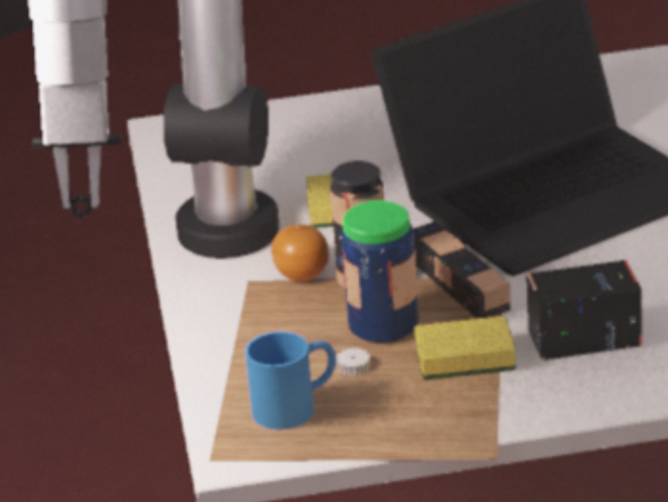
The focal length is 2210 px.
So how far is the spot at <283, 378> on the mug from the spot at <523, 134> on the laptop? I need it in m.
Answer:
0.65 m.
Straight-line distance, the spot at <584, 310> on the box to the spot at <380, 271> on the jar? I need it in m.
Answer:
0.23 m.
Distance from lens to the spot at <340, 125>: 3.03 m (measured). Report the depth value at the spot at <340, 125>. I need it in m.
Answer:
3.03 m.
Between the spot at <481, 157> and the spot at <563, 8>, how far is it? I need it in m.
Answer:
0.23 m.
